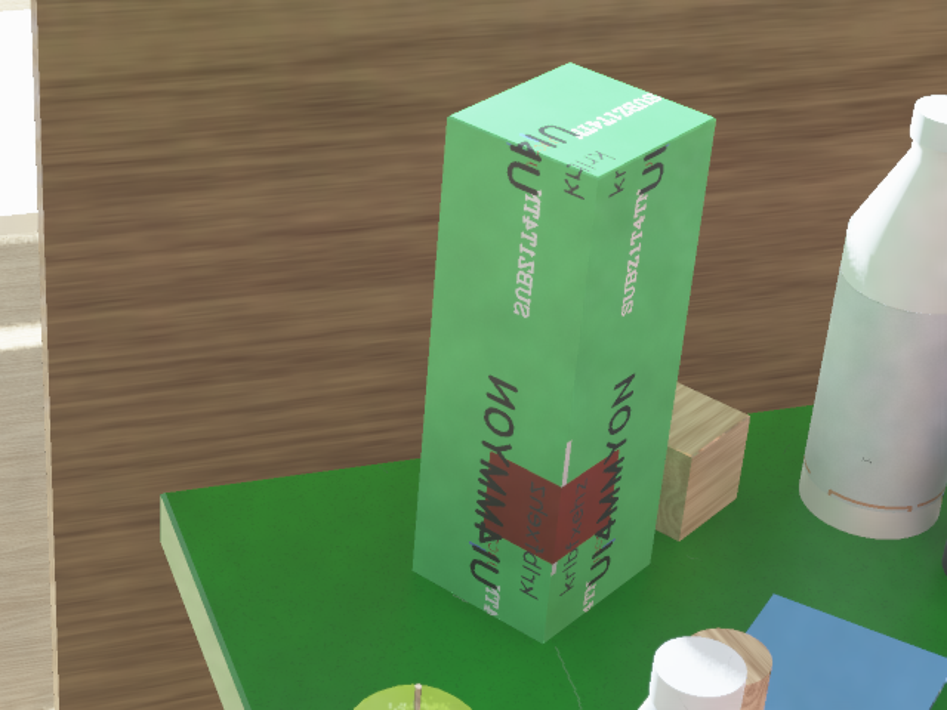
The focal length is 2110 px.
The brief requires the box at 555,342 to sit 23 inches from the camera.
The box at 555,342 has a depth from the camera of 32.1 inches.
